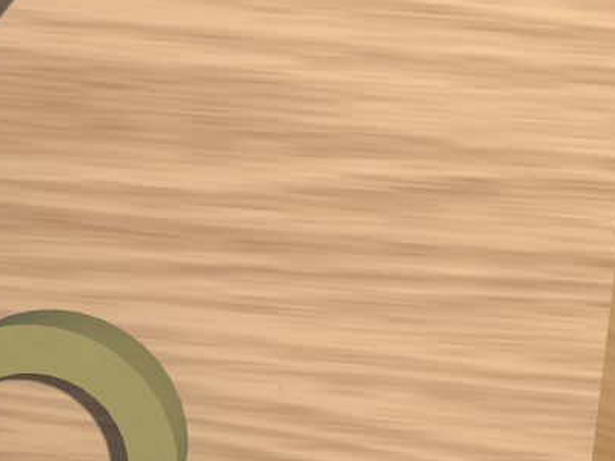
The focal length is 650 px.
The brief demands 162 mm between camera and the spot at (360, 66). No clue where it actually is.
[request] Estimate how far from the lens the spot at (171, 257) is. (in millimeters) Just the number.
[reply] 269
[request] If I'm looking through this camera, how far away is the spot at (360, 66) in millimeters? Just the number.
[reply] 261
